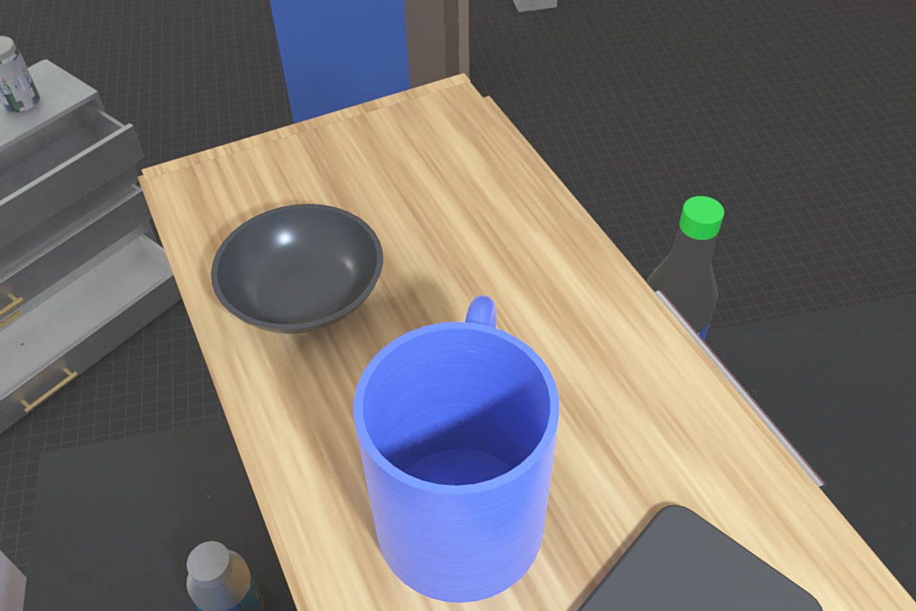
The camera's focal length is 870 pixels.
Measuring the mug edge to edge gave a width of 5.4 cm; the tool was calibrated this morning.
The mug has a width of 5.4 cm.
